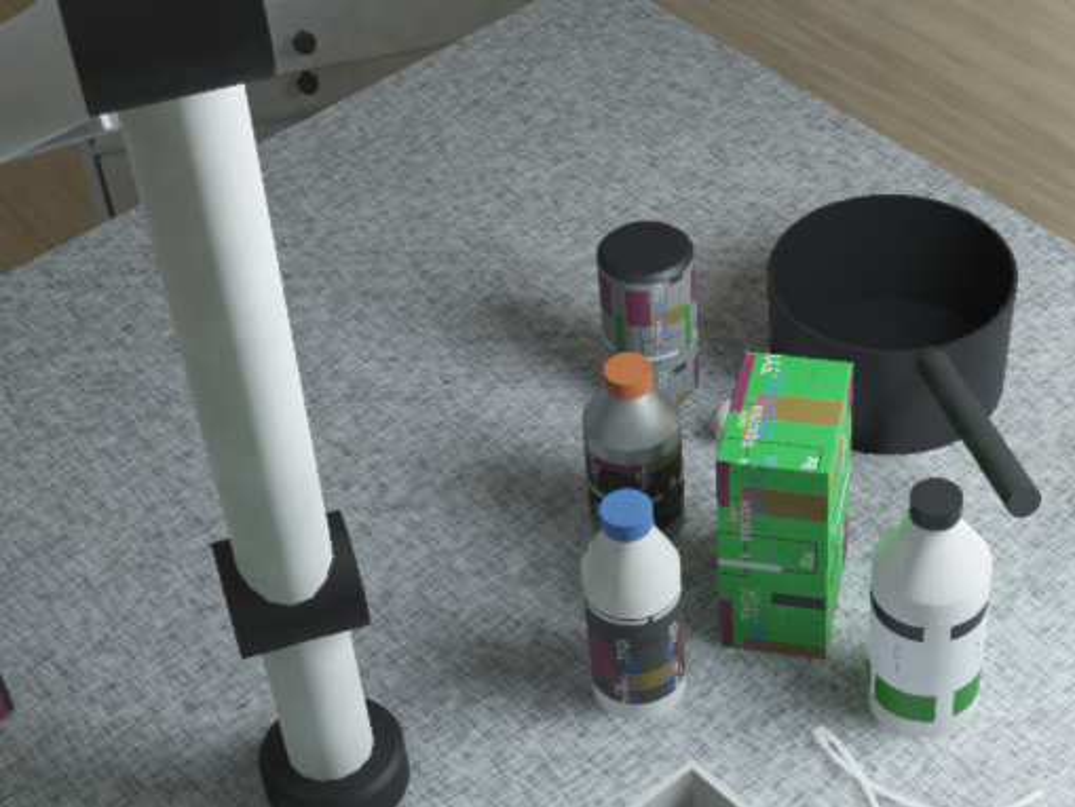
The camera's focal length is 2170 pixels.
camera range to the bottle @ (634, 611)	126 centimeters
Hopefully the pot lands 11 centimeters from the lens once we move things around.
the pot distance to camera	158 centimeters
